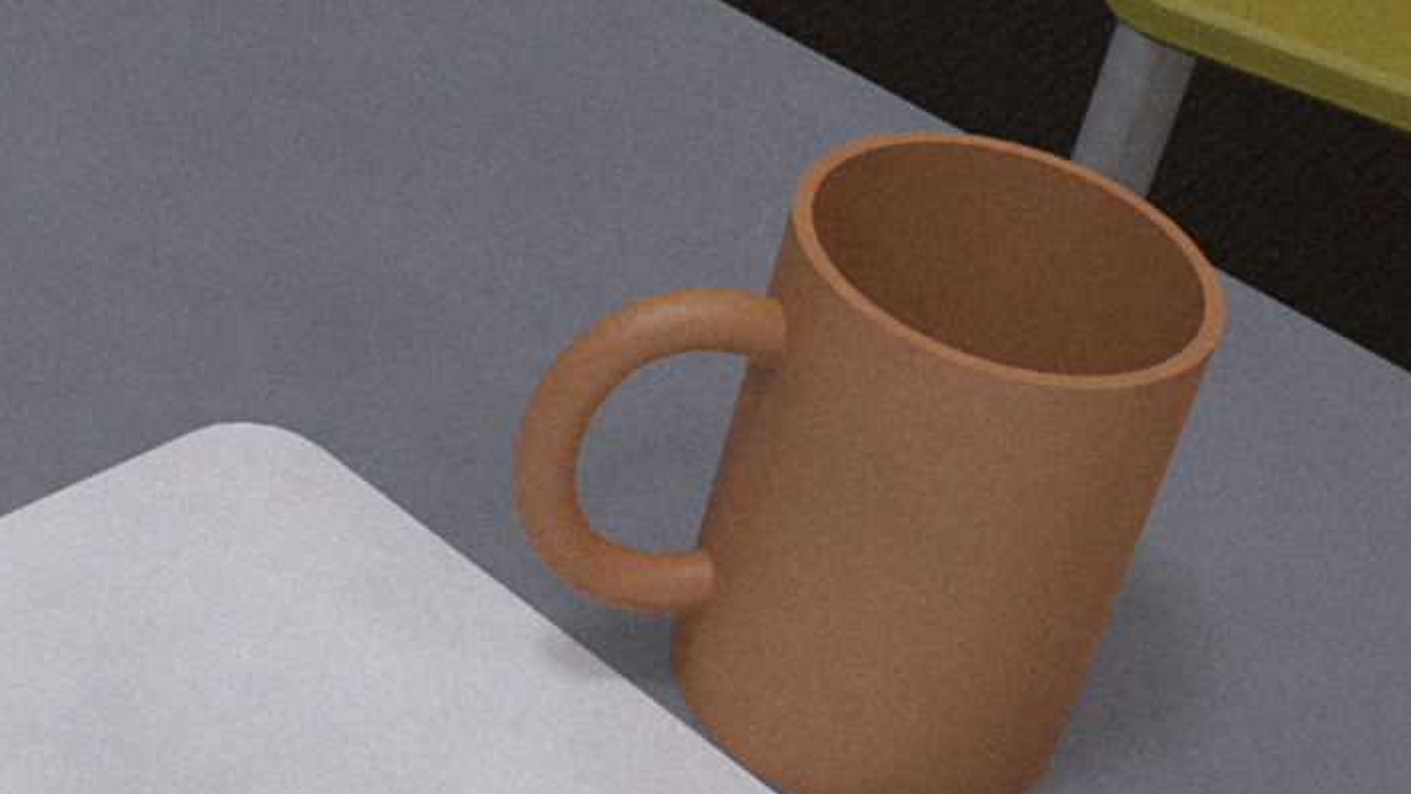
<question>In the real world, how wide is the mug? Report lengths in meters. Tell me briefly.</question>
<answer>It's about 0.095 metres across.</answer>
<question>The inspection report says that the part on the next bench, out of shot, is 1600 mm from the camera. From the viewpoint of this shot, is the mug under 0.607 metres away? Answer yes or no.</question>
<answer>Yes</answer>
